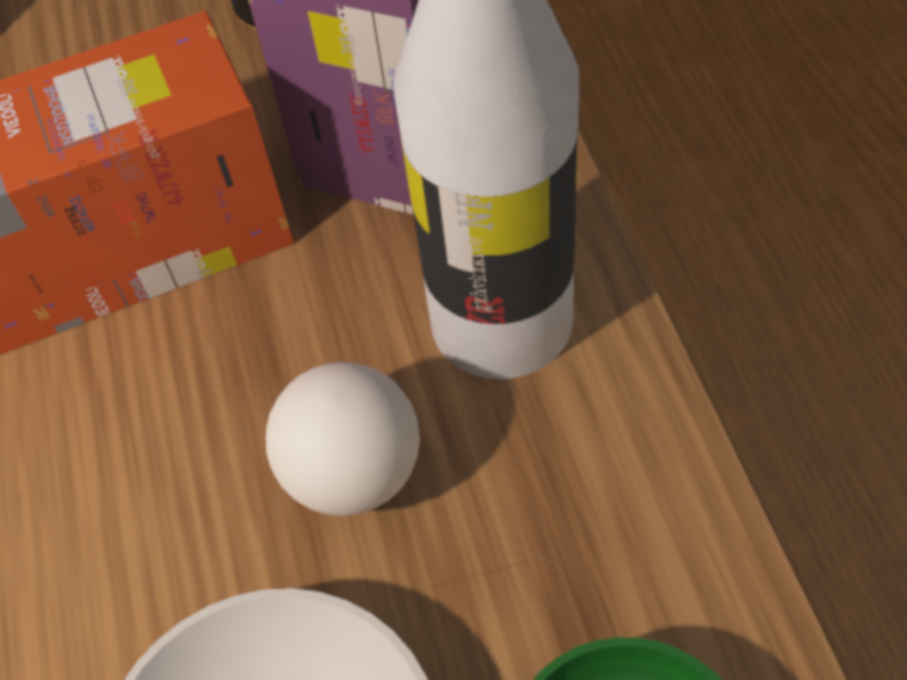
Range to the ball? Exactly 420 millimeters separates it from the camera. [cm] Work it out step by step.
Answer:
Depth = 42.0 cm (as stated)
No estimate is needed, so the answer is 42.0 cm.
